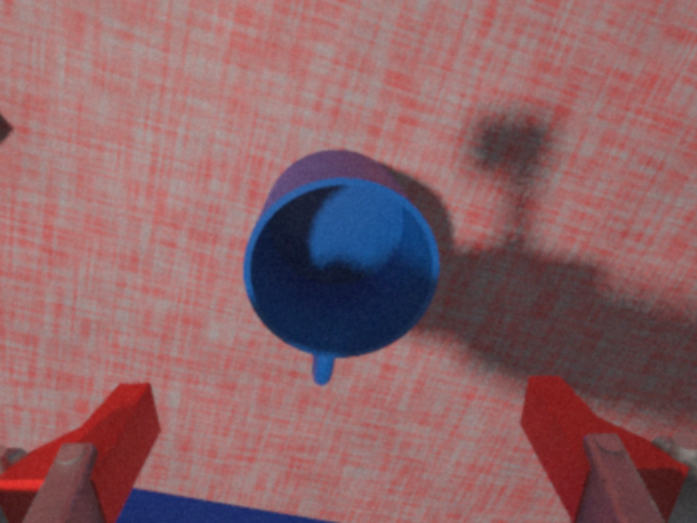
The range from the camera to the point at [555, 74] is 247 mm.
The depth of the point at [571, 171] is 269 mm.
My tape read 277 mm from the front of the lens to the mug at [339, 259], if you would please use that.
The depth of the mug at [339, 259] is 277 mm.
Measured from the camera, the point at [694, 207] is 282 mm away.
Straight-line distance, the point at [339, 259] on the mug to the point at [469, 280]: 87 mm.
